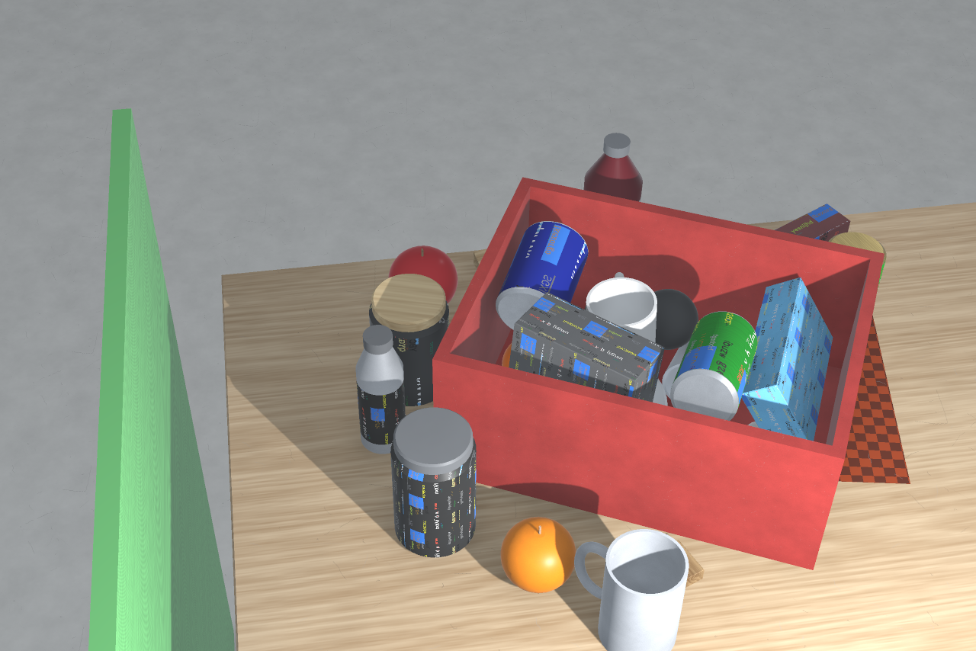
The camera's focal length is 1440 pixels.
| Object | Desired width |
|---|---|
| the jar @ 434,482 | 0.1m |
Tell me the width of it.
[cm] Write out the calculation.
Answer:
Distance ≈ 138.3 cm
Endpoints: (392, 482), (475, 482)
Span in pixels = 475 - 392 = 83 px
Actual span = distance · span in pixels / focal length = 138.3 · 83 / 1440 = 8.0 cm
